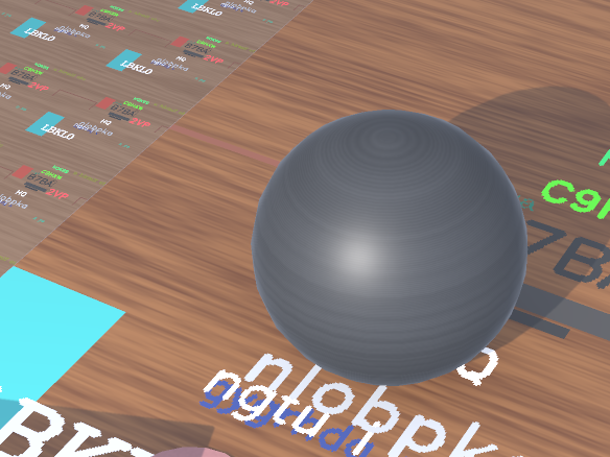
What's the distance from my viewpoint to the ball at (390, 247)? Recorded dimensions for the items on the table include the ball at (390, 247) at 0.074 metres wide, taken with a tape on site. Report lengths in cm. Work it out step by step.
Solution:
Real span ≈ 7.4 cm (as stated)
Edge pixels: (252, 247), (526, 247)
Apparent span = 526 − 252 = 274 px
Focal length ≈ 1400 px
Depth = focal length × real span / apparent span = 1400 × 7.4 / 274 = 37.8 cm
